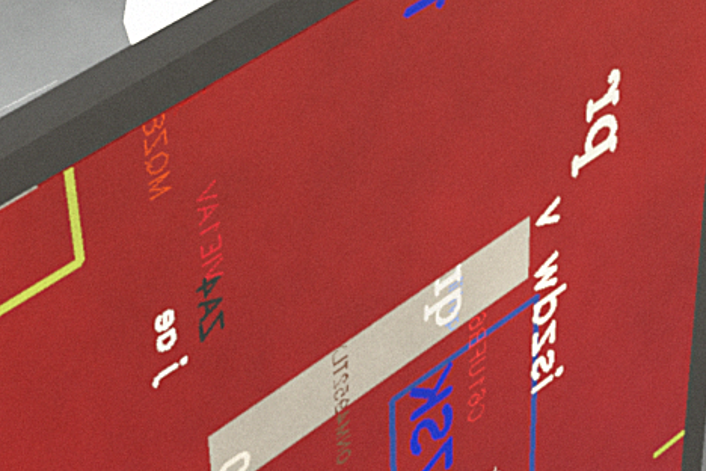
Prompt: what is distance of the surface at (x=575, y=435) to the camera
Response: 0.516m

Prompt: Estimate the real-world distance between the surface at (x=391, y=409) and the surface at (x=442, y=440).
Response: 0.023m

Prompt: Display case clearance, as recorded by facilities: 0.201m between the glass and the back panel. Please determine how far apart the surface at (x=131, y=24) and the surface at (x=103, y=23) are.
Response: 0.261m

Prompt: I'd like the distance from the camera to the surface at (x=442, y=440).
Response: 0.476m

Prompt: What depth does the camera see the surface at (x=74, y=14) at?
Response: 1.207m

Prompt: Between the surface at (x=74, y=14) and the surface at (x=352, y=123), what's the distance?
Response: 0.817m

